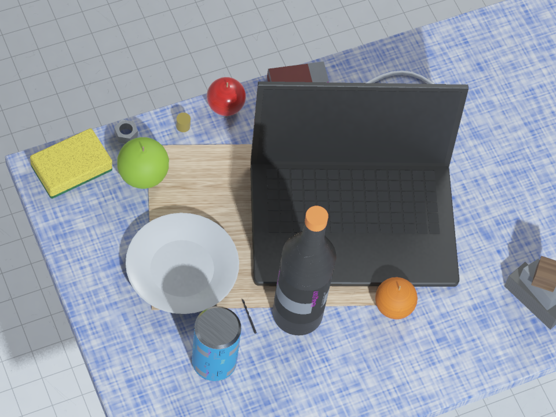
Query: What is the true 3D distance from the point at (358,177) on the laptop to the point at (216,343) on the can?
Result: 1.4 feet
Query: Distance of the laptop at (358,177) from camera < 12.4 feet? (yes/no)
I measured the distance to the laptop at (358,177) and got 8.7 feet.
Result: yes
